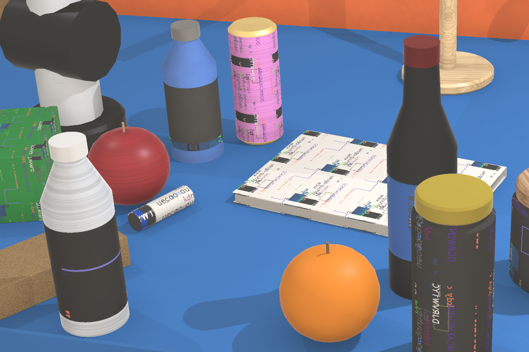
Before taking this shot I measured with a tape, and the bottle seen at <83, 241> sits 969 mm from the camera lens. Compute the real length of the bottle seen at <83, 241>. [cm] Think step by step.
Distance from the camera = 96.9 cm (your figure)
Edges: (65, 132), (99, 335)
Apparent size = sqrt((99 - 65)^2 + (335 - 132)^2) = 206 px
Focal length ≈ 1210 px
True size = distance from the camera * apparent size / focal length = 96.9 * 206 / 1210 = 16.5 cm
